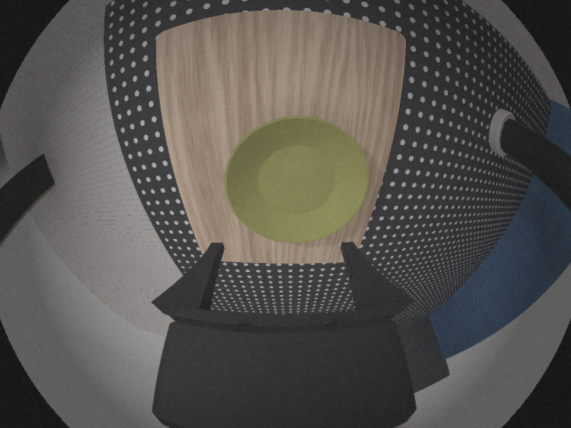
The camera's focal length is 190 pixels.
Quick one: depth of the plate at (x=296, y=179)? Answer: About 23.5 cm
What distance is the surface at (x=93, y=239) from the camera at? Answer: About 123.6 cm
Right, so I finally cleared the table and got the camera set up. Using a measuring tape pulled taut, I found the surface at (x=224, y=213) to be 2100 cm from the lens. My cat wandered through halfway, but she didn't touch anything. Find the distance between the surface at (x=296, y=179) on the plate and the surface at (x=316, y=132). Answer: About 6.8 cm
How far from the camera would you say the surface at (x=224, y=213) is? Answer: It looks closer to 27.2 cm, so I'd double-check that 2100 cm.
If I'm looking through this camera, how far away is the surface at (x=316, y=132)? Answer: About 18.7 cm
